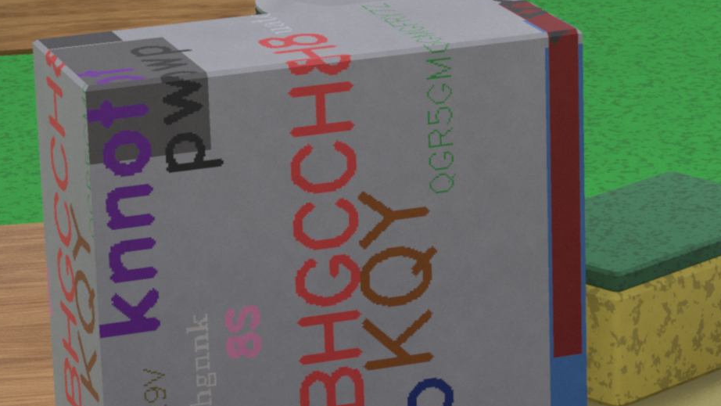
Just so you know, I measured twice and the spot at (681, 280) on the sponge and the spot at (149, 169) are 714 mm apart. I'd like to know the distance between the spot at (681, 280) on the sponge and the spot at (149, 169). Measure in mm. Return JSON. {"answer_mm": 714}
